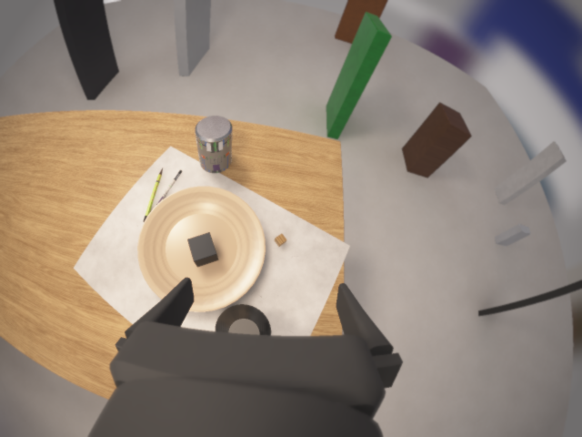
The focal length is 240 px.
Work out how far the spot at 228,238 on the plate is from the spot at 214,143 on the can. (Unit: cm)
18 centimetres.
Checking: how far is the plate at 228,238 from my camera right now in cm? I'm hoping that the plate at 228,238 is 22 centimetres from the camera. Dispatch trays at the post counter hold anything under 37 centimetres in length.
45 centimetres.
